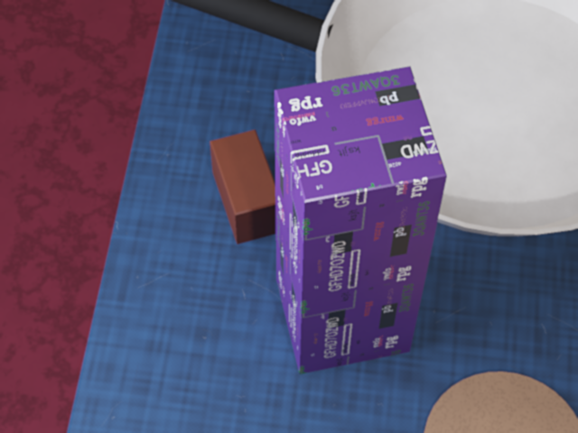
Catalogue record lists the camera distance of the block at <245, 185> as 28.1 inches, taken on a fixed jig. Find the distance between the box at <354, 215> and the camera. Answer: roughly 21.8 inches
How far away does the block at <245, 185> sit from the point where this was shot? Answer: 28.1 inches
